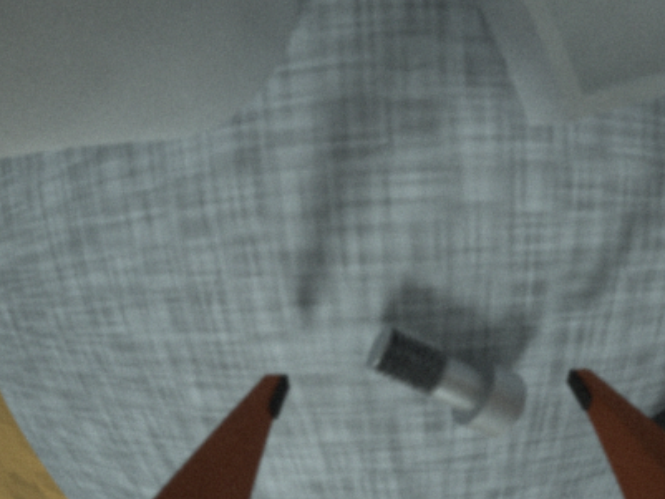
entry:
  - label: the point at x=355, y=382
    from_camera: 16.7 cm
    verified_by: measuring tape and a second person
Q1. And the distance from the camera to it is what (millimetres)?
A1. 167 mm

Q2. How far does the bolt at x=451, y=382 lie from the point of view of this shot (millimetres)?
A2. About 133 mm

